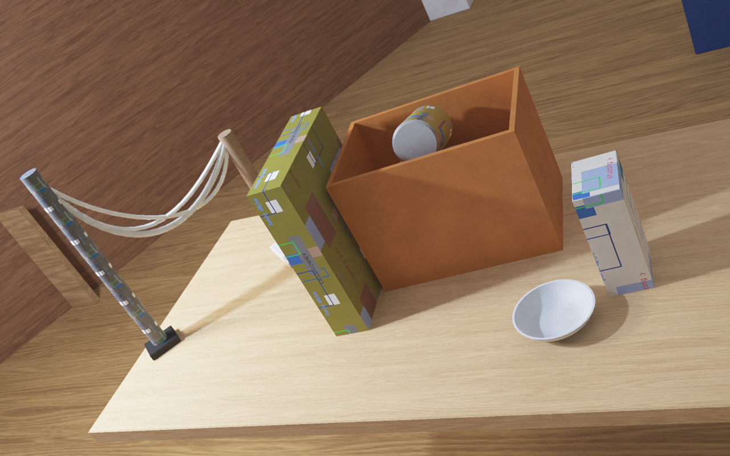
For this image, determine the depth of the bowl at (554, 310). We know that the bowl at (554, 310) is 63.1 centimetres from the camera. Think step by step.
Distance ≈ 63.1 cm, as given
So the depth is 63.1 cm.
